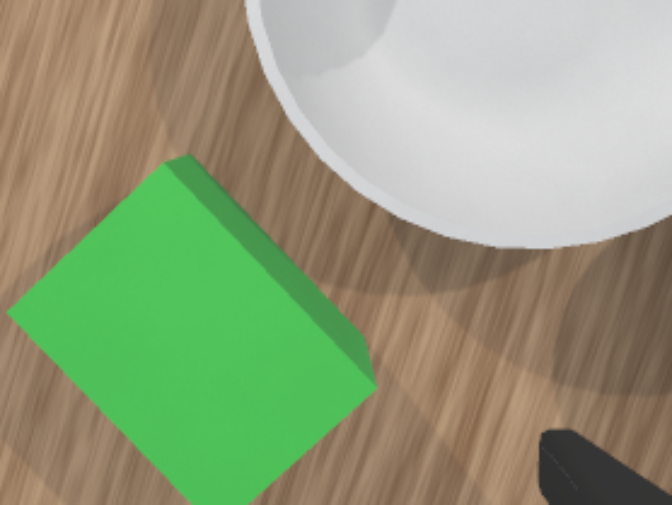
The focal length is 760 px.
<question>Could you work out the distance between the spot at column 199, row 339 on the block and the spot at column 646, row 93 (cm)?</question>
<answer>12 centimeters</answer>
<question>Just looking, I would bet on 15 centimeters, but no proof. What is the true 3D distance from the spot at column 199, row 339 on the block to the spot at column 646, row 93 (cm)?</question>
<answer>12 centimeters</answer>
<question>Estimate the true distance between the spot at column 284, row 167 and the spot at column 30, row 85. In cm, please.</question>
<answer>7 centimeters</answer>
